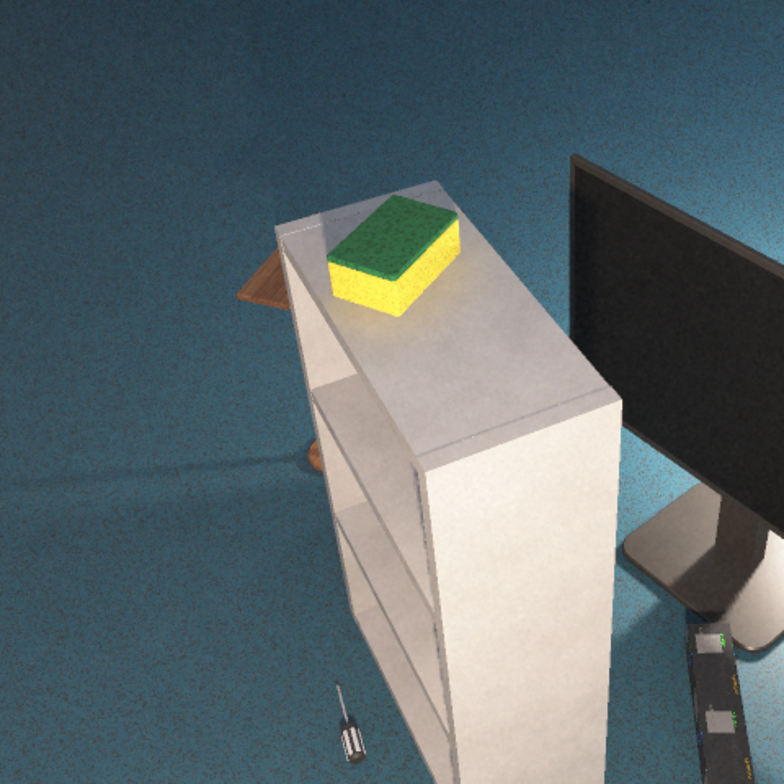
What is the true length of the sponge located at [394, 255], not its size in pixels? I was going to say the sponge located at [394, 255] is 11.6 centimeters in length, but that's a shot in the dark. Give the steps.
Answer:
Depth ≈ 92.2 cm
Edges: (350, 299), (437, 208)
Size in the image = √((437 - 350)² + (299 - 208)²) = 126 px
Focal length ≈ 1170 px
Actual size = depth · size in the image / focal length = 92.2 · 126 / 1170 = 9.9 cm
